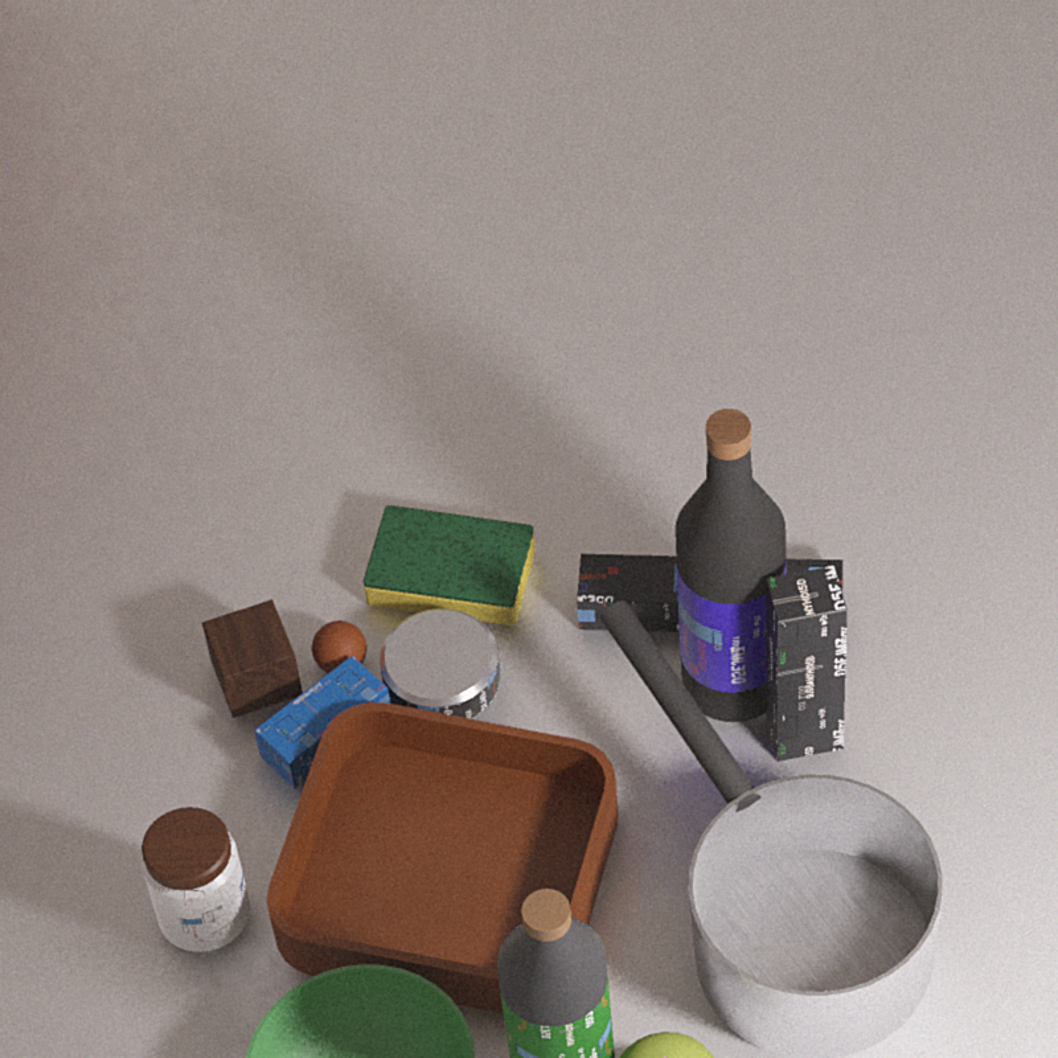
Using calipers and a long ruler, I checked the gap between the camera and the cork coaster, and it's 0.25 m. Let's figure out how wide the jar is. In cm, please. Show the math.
Distance: about 228.9 cm
Endpoints: (148, 891), (241, 867)
Size in the image = sqrt((241 - 148)^2 + (891 - 867)^2) = 96 px
Focal length: about 3410 px
True size = distance * size in the image / focal length = 228.9 * 96 / 3410 = 6.4 cm
